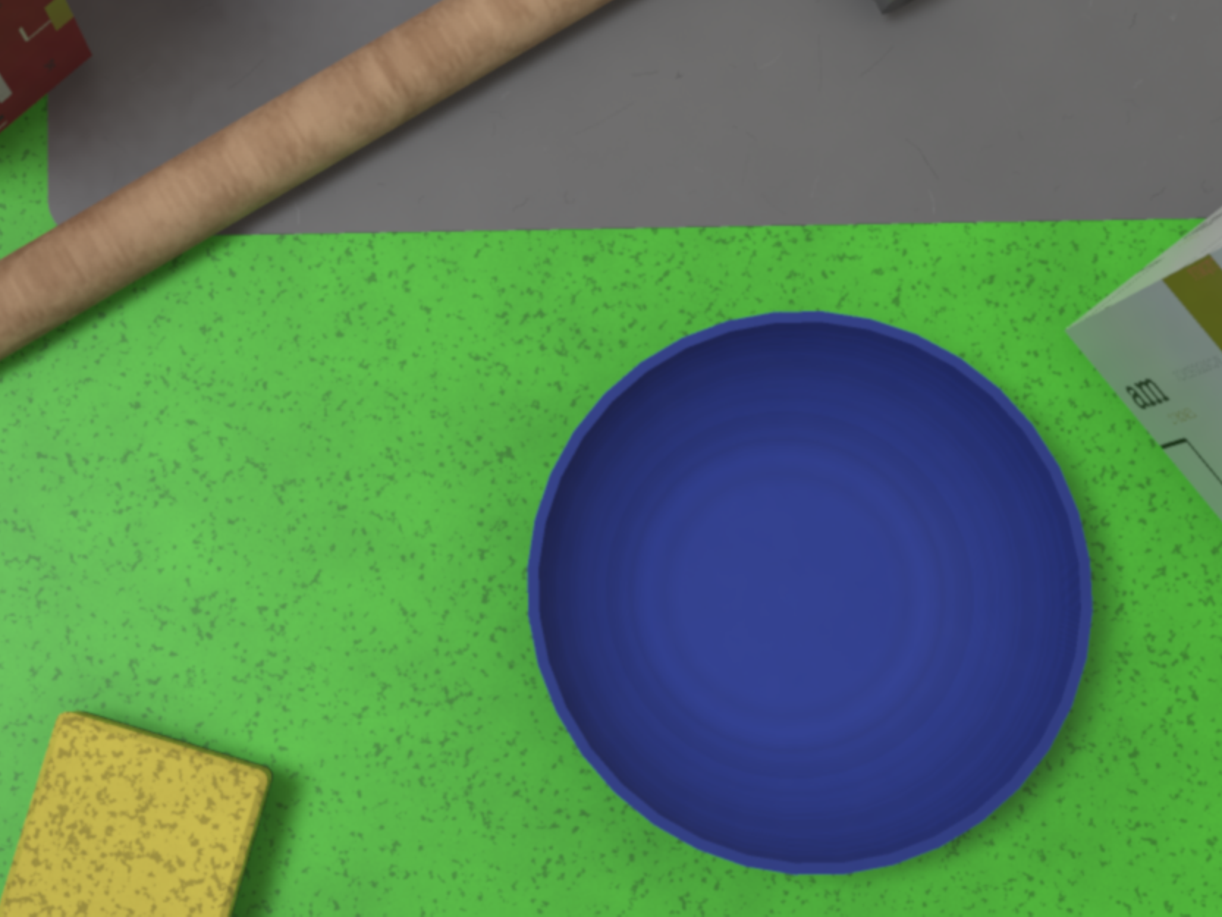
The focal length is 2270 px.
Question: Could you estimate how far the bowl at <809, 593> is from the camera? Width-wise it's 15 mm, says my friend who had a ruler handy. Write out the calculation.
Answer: 15 mm can't be right, so I'll go by the picture.
True size ≈ 14.8 cm
Opposite edges: (528, 592), (1090, 592)
Size in pixels = 1090 − 528 = 562 px
Distance = focal length × true size ÷ size in pixels = 2270 × 14.8 ÷ 562 = 59.8 cm
